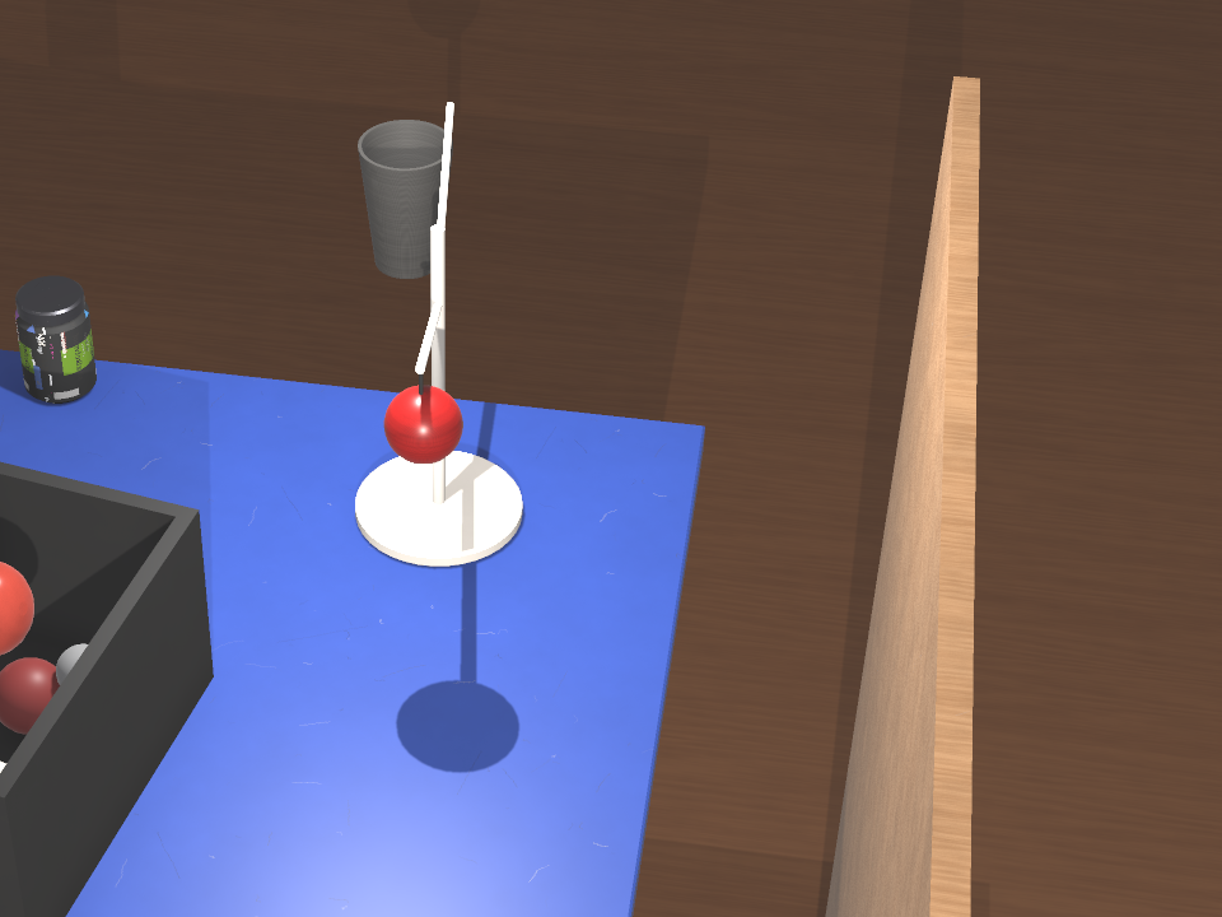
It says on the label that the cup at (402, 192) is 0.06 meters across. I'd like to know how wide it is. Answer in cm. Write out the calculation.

Real span = 6.0 cm (as stated)
So the width is 6.0 cm.
